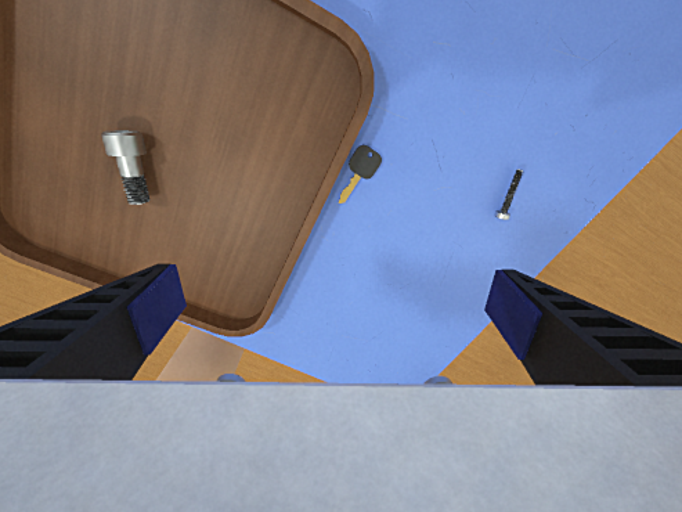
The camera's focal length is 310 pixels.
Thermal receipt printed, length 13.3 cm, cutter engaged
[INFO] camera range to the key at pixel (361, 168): 24.1 cm.
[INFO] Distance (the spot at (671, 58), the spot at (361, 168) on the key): 22 cm.
